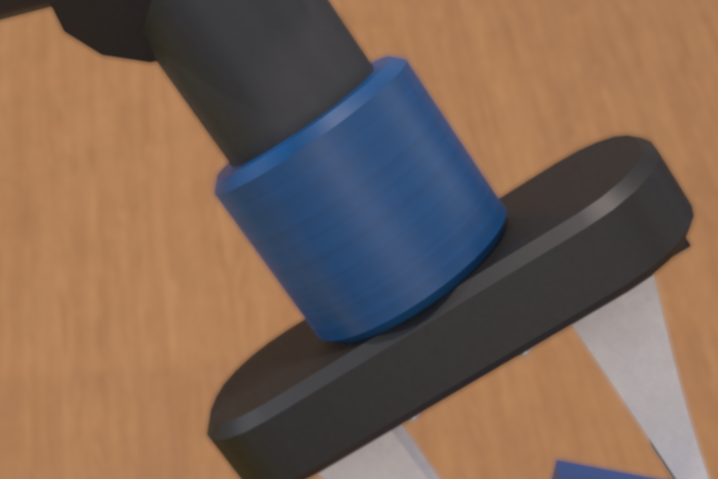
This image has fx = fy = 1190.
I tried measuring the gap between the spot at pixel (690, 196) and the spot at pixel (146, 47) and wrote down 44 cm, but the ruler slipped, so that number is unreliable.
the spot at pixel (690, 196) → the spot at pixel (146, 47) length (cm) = 152
